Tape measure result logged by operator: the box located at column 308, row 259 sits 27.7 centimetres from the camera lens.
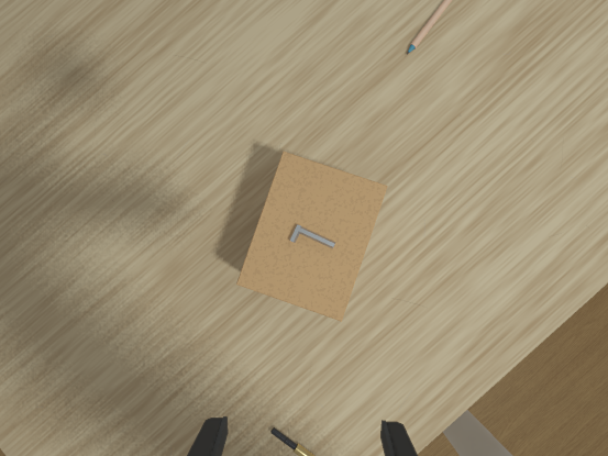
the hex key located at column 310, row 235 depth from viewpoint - 27.4 centimetres
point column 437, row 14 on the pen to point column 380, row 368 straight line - 32.5 centimetres
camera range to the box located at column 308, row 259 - 27.7 centimetres
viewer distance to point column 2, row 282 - 35.8 centimetres
